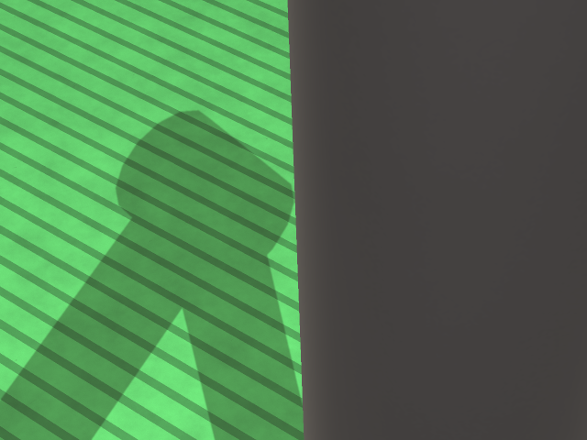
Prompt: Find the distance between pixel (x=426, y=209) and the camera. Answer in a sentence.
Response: The distance between the lens and pixel (x=426, y=209) is 171 mm.

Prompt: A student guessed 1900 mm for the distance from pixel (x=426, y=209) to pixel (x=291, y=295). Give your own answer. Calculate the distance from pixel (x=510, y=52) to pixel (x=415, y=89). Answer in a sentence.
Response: The direct distance between pixel (x=510, y=52) and pixel (x=415, y=89) works out to 12 mm.

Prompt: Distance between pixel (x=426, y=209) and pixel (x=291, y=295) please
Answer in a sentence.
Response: The distance from pixel (x=426, y=209) to pixel (x=291, y=295) is 1786 mm.

